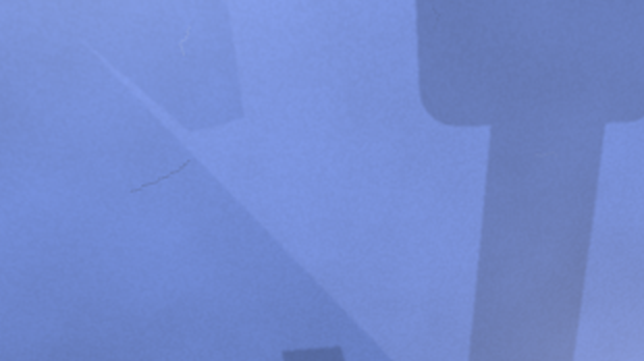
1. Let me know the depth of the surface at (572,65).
The depth is 0.147 m.
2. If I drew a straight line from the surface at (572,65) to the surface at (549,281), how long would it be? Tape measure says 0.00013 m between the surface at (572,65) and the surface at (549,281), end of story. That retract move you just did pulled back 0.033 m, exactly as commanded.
It looks closer to 0.042 m, so I'd double-check that 0.00013 m.
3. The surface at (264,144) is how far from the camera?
It's roughly 0.149 m from the lens.
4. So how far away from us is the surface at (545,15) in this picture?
Its depth is about 0.144 m.
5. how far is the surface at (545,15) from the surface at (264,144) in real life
~0.053 m
